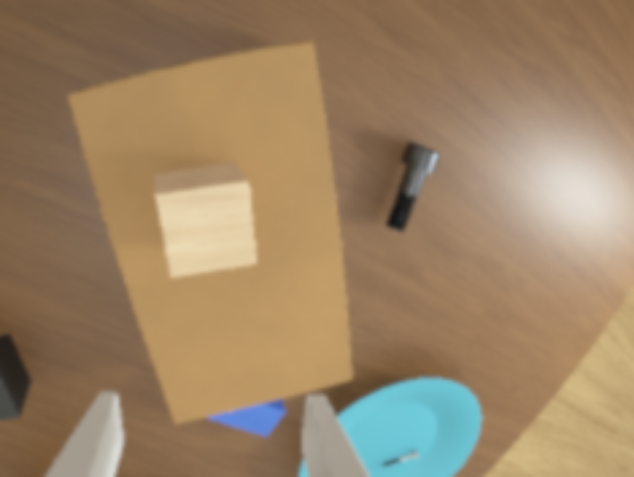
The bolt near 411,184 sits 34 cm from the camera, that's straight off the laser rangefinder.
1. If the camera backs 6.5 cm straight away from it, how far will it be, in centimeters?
That would be 40.5 cm.
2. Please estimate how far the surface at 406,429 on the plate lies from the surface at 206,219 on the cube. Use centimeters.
It comes to 34.5 cm.
